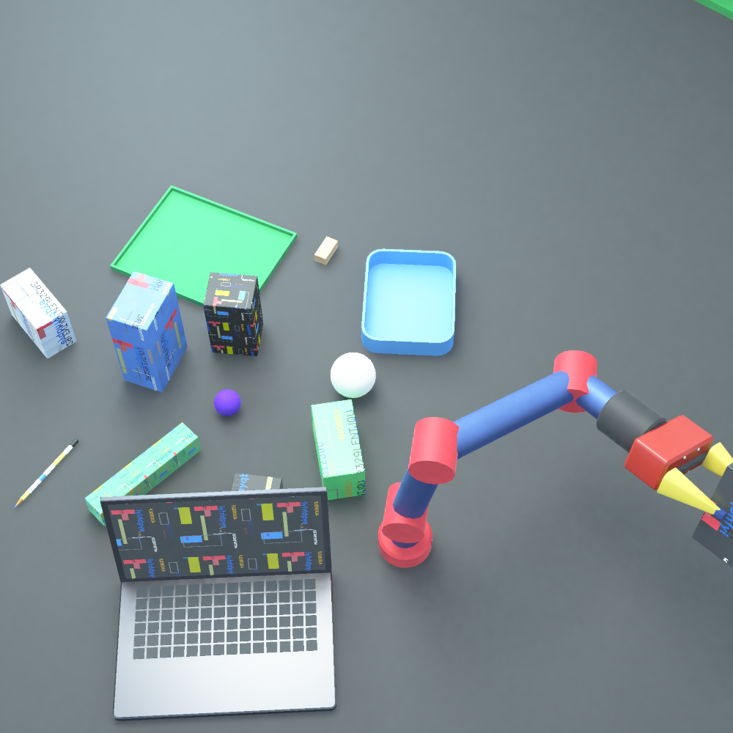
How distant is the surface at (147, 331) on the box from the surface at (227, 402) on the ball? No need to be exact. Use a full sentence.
A string stretched from the surface at (227, 402) on the ball to the surface at (147, 331) on the box would measure 18 cm.
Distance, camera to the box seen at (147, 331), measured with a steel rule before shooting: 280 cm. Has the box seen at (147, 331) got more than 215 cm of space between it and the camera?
Yes
